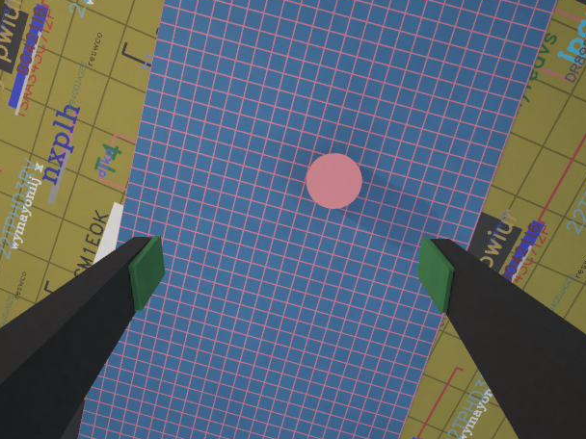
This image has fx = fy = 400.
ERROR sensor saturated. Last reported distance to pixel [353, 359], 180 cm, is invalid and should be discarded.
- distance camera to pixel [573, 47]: 27.5 cm
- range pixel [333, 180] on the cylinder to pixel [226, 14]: 13.9 cm
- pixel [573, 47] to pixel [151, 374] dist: 39.4 cm
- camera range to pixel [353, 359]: 31.7 cm
